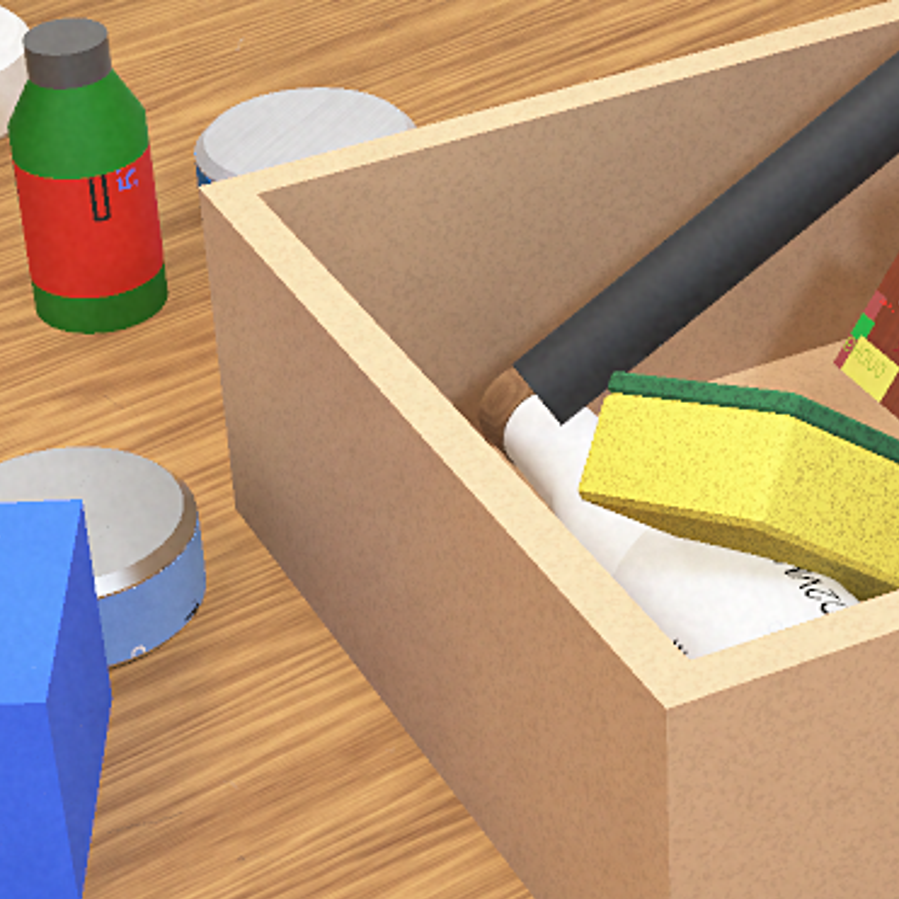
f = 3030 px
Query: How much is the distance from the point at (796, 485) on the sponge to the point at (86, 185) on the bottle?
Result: 0.367 m
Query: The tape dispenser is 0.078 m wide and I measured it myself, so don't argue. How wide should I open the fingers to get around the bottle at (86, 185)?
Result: 0.047 m
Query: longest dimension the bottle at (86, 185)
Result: 0.112 m
